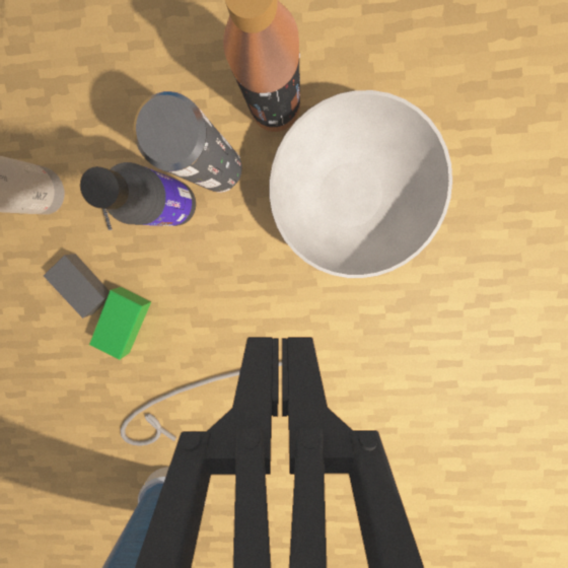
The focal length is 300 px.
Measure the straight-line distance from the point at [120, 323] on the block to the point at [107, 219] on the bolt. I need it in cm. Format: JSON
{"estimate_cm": 12.3}
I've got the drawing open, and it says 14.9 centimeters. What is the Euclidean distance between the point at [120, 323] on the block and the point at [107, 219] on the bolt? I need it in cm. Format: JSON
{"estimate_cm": 14.9}
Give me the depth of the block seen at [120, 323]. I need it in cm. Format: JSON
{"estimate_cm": 43.2}
